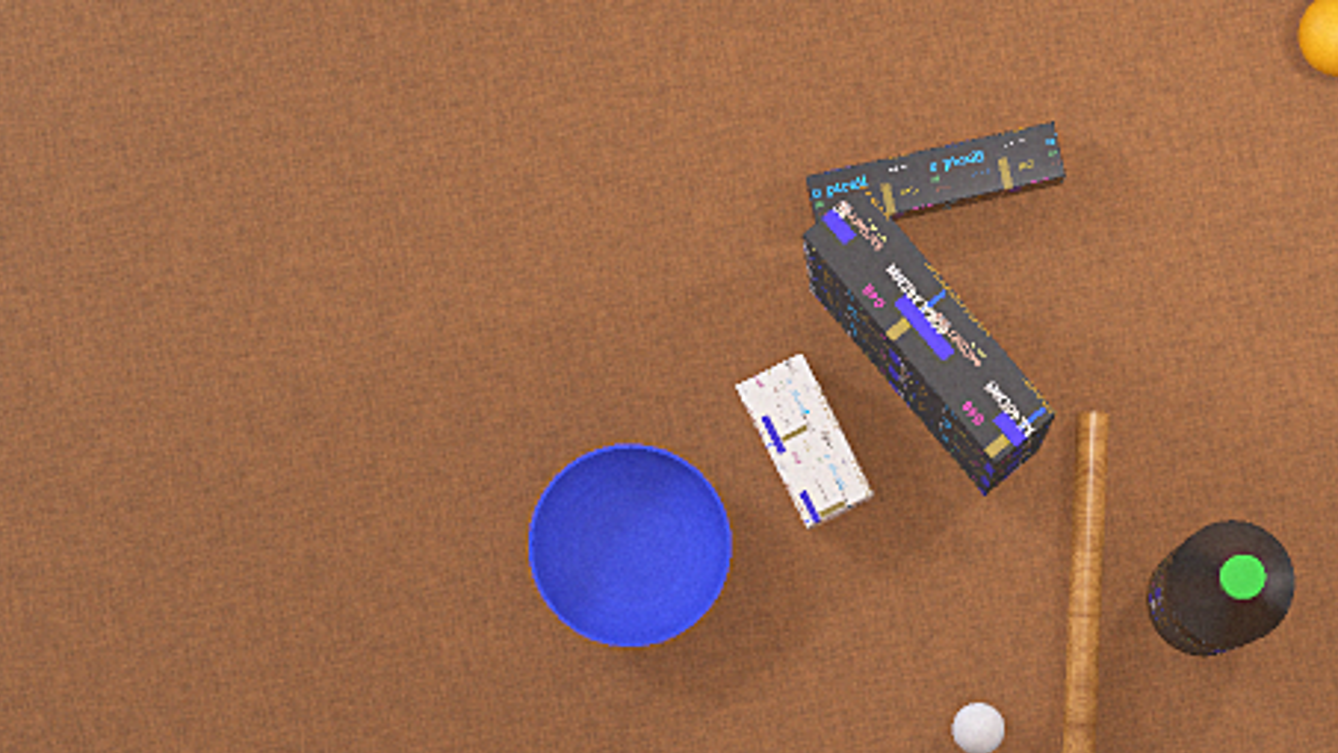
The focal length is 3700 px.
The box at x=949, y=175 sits 280 centimetres from the camera.
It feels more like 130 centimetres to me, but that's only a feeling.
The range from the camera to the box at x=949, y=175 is 280 centimetres.
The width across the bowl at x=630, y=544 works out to 15 centimetres.
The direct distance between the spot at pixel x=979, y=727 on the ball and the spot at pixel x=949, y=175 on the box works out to 42 centimetres.
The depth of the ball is 279 centimetres.
